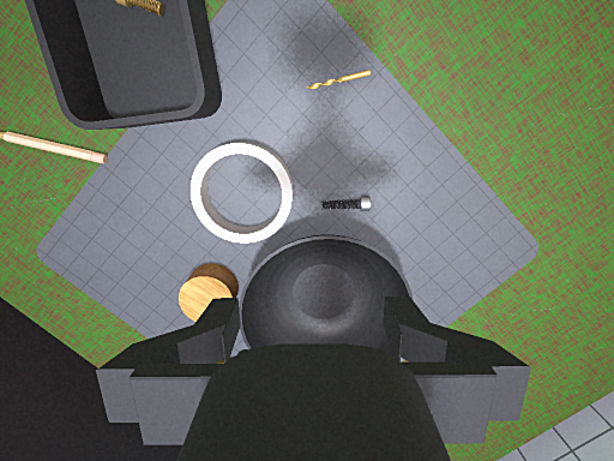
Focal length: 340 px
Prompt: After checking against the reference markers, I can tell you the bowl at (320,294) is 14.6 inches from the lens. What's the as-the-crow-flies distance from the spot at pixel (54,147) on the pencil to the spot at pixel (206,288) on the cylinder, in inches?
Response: 7.6 inches

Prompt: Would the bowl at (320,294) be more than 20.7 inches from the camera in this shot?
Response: No

